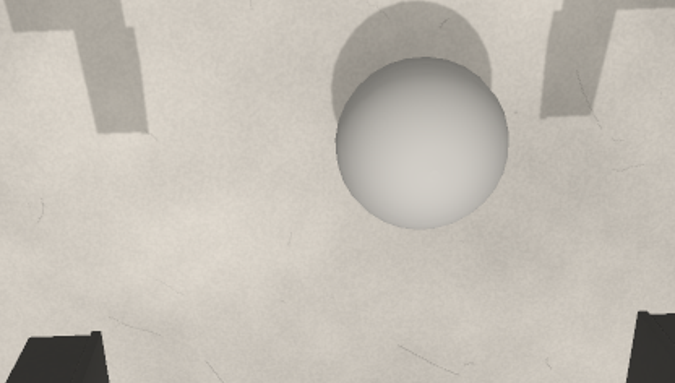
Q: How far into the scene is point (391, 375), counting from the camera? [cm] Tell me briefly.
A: 20.7 cm.
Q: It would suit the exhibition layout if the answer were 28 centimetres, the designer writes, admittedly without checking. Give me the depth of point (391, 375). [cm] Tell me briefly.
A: It's roughly 20.7 cm from the lens.
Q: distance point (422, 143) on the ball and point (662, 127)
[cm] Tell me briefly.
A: Just about 6.8 cm.
